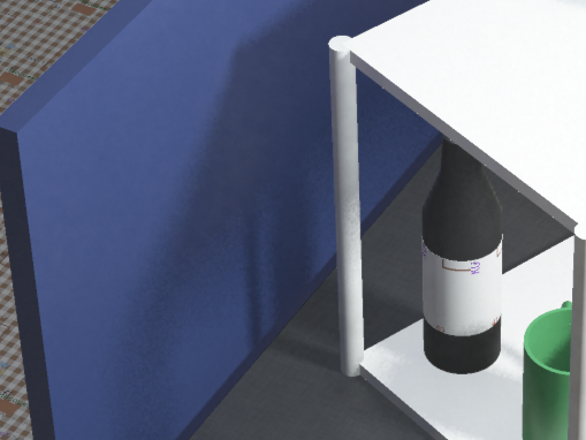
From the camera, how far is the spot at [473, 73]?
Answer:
The depth is 2.09 meters.
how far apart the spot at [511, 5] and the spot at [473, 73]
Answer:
It comes to 0.08 meters.
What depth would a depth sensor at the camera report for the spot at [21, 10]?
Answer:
Looks like 3.88 meters.
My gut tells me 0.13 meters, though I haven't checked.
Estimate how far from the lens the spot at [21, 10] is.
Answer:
The spot at [21, 10] sits about 3.88 meters away.
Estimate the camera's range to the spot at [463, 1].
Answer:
Close to 2.15 meters.
